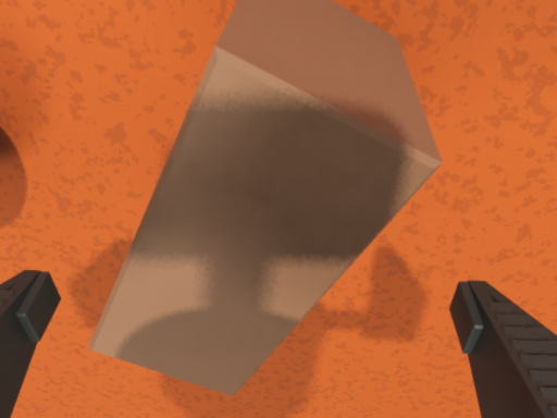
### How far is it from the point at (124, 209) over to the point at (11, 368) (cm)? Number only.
10.9

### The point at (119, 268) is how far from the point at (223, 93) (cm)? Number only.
17.1

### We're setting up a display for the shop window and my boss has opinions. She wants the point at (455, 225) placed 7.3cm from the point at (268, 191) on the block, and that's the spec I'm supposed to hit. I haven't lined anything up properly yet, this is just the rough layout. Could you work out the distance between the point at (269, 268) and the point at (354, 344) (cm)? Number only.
16.3

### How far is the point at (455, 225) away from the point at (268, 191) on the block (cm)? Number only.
12.9

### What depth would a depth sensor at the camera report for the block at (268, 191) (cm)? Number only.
10.1

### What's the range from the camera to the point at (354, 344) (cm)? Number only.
26

